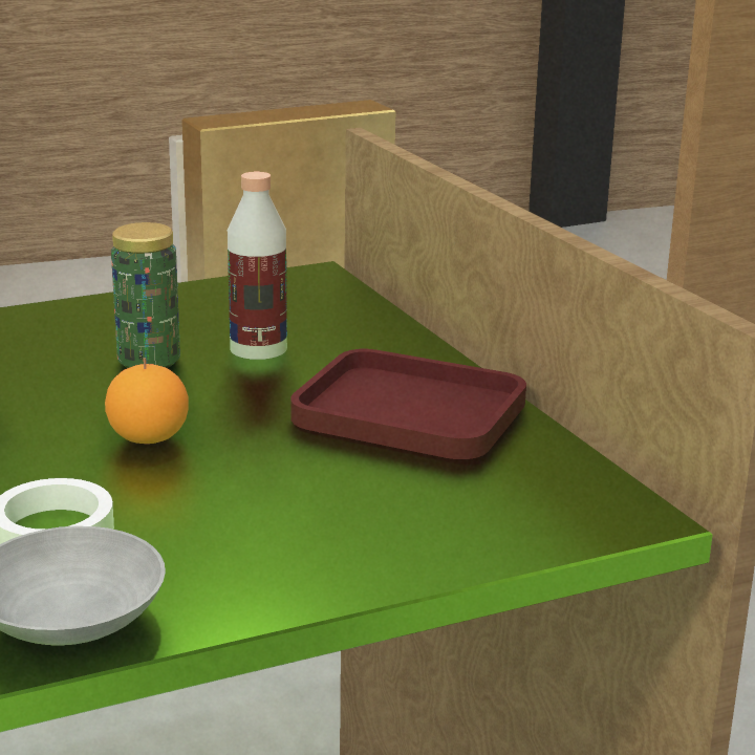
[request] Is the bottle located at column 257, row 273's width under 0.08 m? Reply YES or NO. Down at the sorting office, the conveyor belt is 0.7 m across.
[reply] YES
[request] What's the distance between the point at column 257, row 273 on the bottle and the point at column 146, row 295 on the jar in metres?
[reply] approximately 0.12 m
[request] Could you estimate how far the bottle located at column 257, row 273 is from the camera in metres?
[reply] approximately 1.44 m
